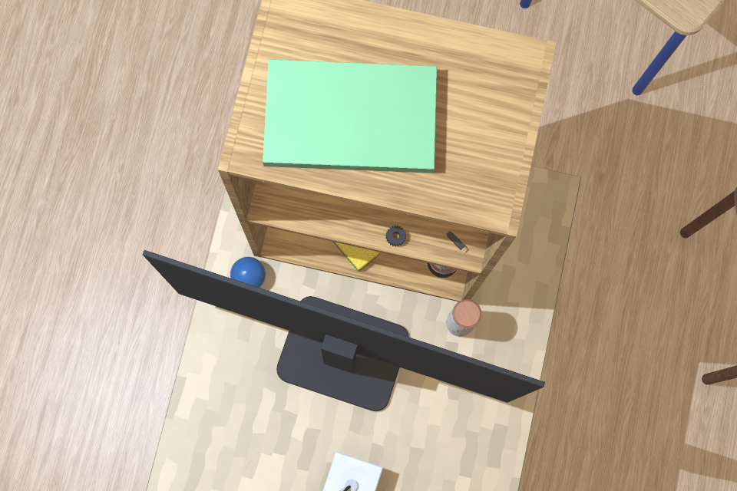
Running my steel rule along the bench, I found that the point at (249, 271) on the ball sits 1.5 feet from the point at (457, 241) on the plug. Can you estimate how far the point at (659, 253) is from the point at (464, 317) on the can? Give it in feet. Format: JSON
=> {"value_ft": 3.6}
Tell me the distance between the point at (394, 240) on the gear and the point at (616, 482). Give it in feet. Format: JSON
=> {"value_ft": 4.3}
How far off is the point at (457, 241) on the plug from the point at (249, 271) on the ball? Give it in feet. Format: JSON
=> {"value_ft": 1.5}
